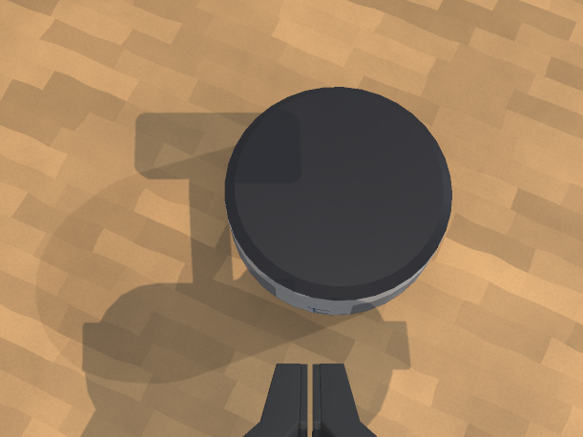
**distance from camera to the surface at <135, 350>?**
~0.287 m

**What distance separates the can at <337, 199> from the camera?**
~0.27 m

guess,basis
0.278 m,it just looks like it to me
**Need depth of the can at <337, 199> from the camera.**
~0.27 m

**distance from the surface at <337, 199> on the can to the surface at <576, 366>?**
~0.115 m

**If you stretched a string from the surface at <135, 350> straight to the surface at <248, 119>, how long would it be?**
~0.107 m

